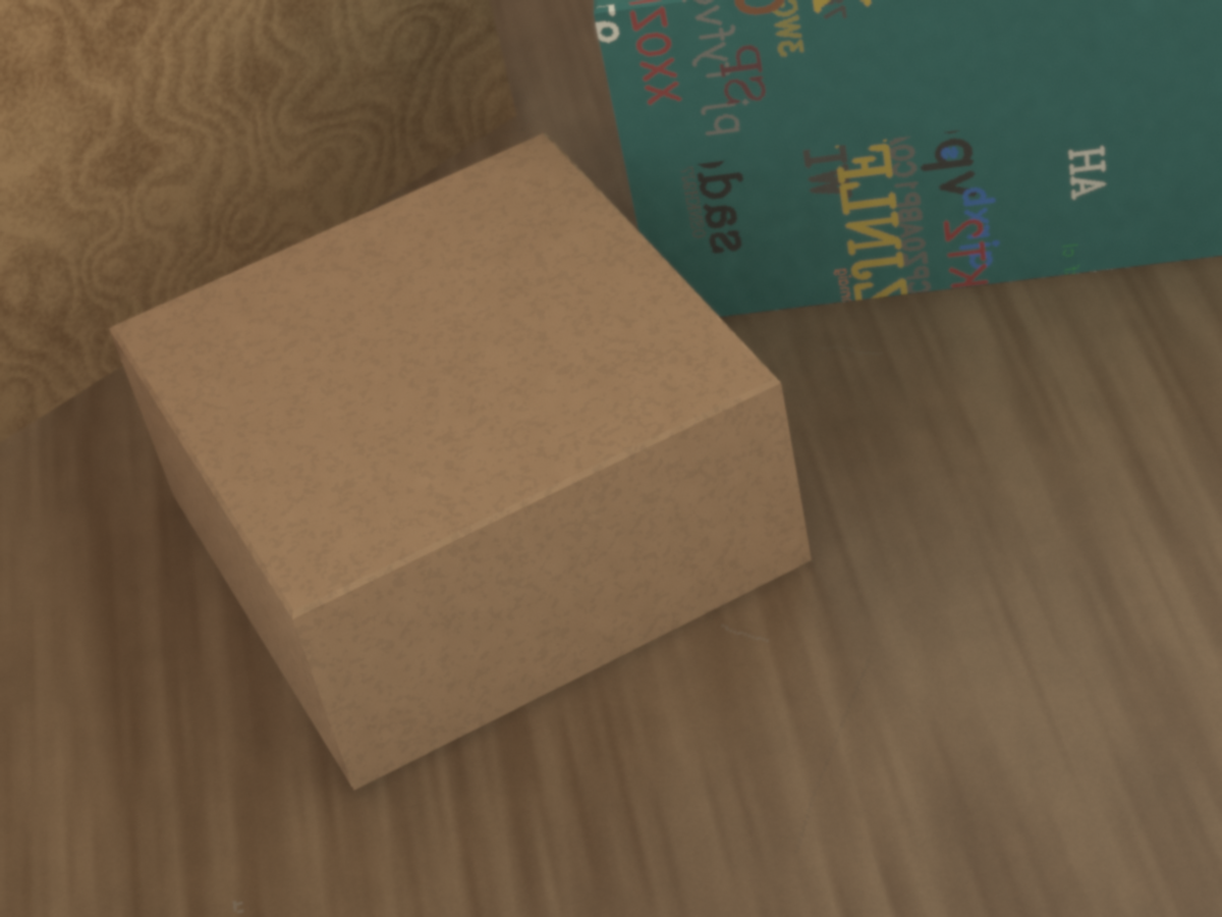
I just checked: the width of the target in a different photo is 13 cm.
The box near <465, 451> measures 10 cm across.
